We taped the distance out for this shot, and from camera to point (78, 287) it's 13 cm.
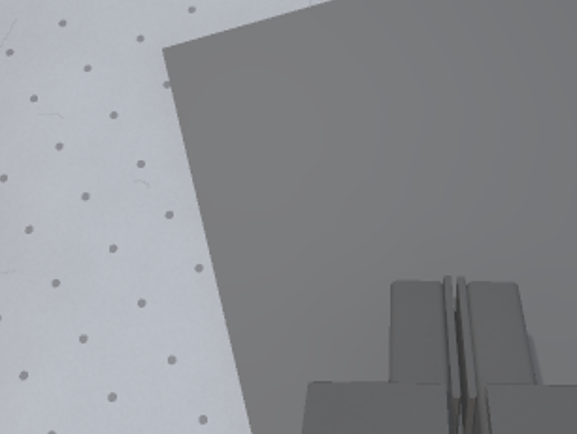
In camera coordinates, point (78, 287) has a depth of 13 cm.
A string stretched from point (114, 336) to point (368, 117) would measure 5 cm.
